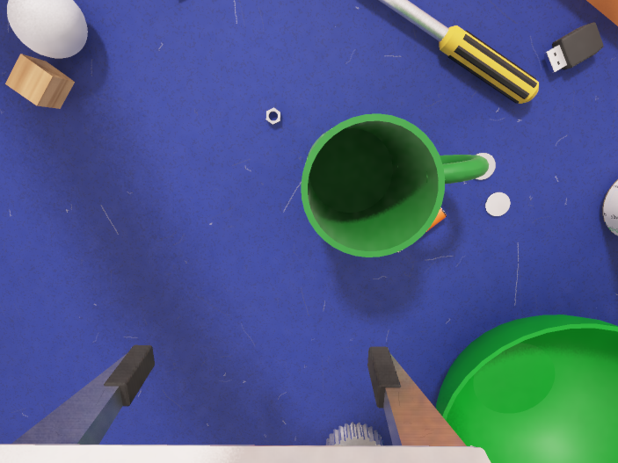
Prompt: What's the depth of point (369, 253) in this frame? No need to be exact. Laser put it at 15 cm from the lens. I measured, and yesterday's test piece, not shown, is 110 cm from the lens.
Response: 15 cm

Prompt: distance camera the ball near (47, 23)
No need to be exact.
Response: approximately 18 cm

